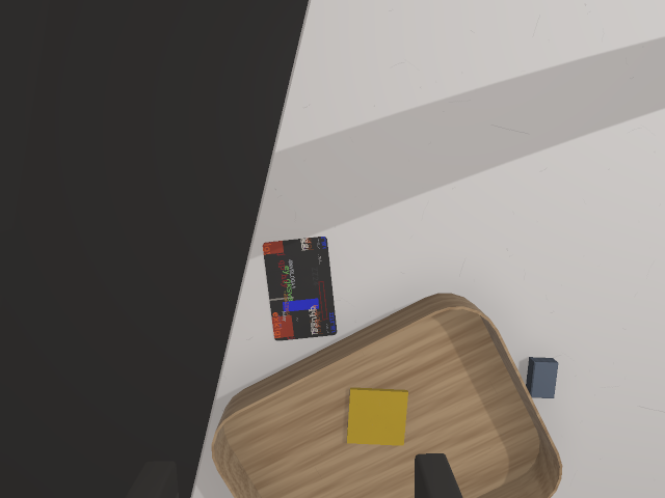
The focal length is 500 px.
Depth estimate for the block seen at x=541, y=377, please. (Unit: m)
0.428 metres

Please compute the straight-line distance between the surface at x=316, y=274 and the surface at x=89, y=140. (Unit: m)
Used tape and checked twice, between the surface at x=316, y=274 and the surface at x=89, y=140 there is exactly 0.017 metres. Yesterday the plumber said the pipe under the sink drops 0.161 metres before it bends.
About 1.004 metres, going by the photo. Is 0.017 metres a typo?

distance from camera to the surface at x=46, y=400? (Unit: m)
1.308 metres

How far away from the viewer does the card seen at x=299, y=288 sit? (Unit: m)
0.425 metres

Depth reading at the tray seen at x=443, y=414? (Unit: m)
0.443 metres

